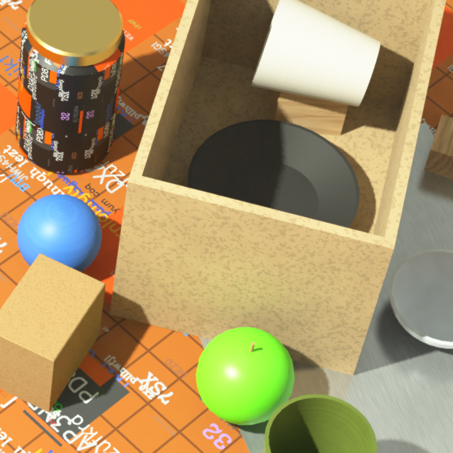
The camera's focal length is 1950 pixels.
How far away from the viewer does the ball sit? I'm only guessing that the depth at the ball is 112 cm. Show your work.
Actual span ~ 6.6 cm
Edges: (17, 226), (101, 236)
Span in the image = sqrt((101 - 17)**2 + (236 - 226)**2) = 85 px
Depth = focal length * actual span / span in the image = 1950 * 6.6 / 85 = 151.4 cm
